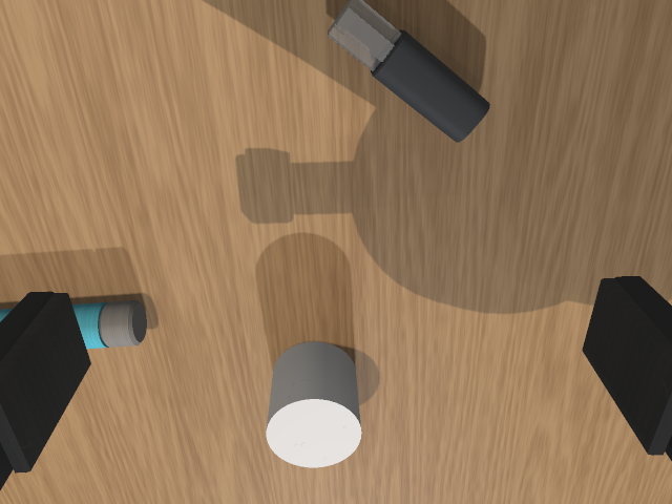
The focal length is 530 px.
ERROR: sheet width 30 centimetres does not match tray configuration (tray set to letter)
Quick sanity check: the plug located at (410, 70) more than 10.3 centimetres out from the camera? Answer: yes
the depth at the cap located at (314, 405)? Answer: around 16.6 centimetres
